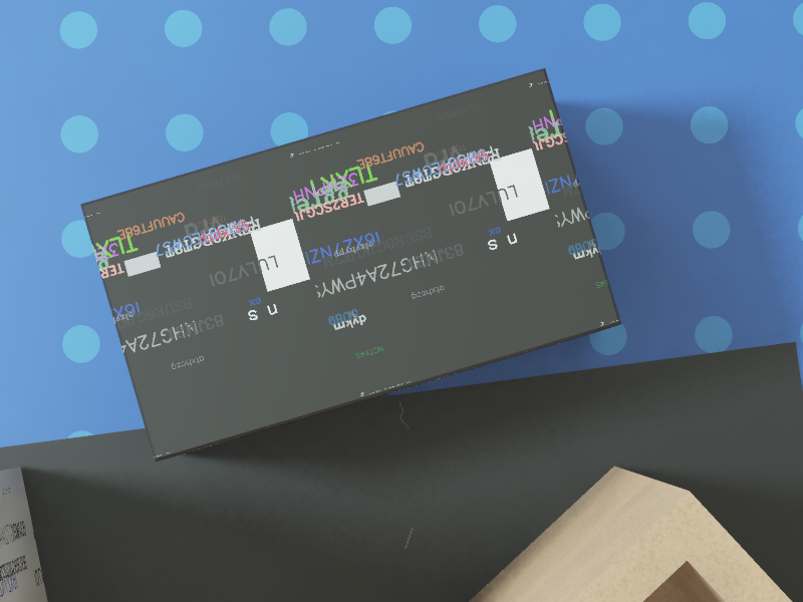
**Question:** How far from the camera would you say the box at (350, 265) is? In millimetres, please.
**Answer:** 587 mm

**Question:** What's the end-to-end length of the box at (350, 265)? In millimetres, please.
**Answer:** 131 mm

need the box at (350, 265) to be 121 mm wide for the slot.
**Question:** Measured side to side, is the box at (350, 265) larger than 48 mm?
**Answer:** yes

